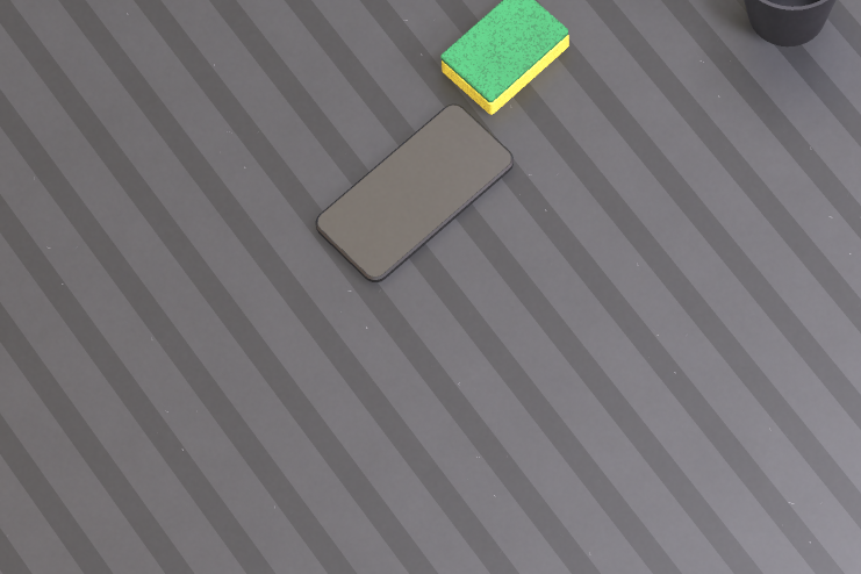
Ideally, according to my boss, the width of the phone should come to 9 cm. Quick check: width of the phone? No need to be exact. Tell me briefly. In reality, the phone is 7 cm wide.
